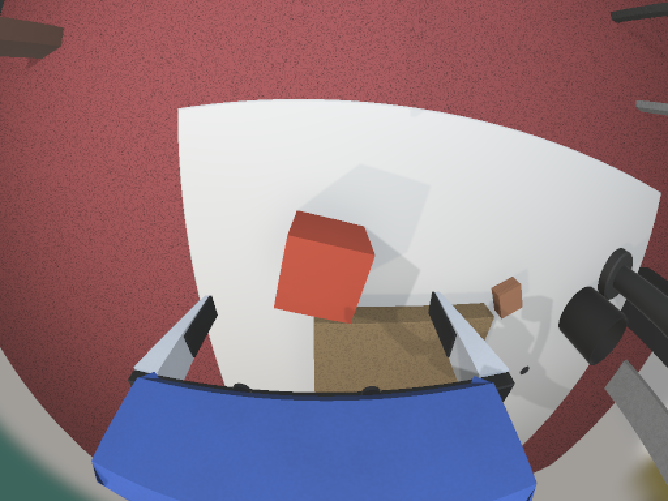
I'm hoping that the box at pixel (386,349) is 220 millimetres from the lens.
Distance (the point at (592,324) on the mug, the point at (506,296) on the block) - 171 millimetres
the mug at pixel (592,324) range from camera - 249 millimetres
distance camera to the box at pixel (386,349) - 276 millimetres
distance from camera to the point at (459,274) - 276 millimetres
